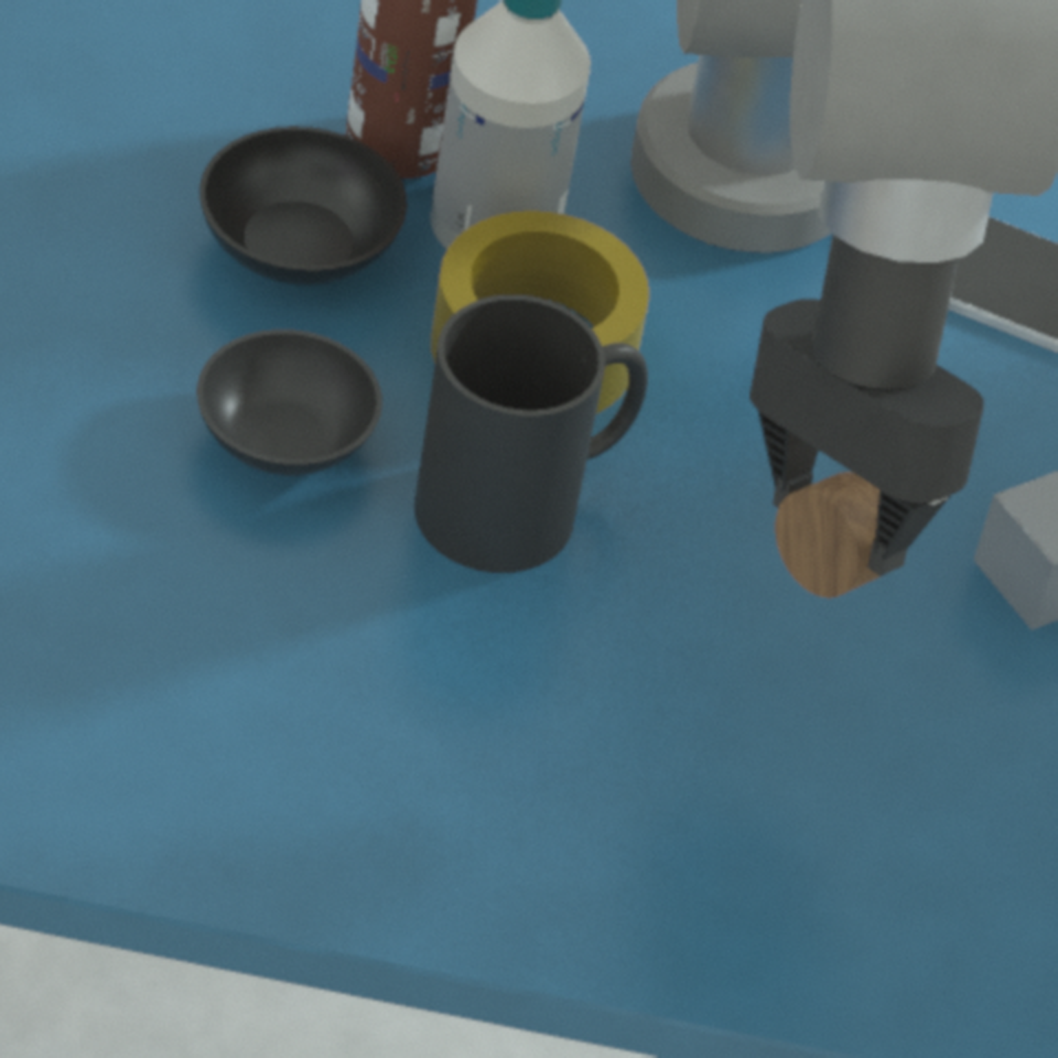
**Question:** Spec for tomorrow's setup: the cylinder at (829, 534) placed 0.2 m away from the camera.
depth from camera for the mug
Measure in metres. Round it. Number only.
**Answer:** 1.9

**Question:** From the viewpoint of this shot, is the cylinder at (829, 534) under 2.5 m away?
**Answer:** Yes

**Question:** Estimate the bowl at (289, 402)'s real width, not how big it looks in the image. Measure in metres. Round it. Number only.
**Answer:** 0.1

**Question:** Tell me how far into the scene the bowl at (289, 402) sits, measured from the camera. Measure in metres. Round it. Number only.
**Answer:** 2

